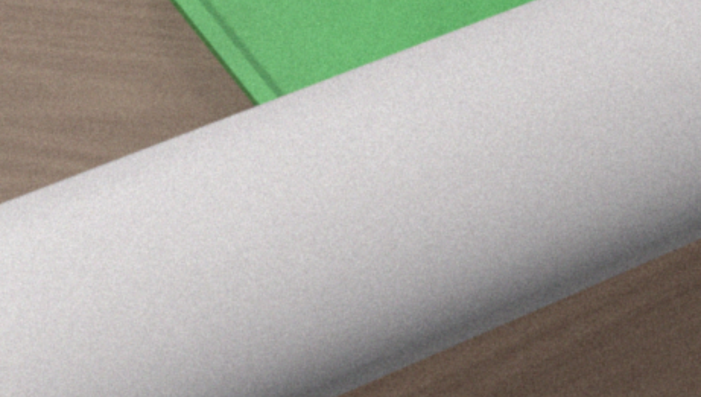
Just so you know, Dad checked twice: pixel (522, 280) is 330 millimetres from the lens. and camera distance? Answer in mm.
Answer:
330 millimetres
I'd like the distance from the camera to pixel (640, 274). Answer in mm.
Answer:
630 millimetres
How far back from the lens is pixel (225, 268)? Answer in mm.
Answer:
309 millimetres
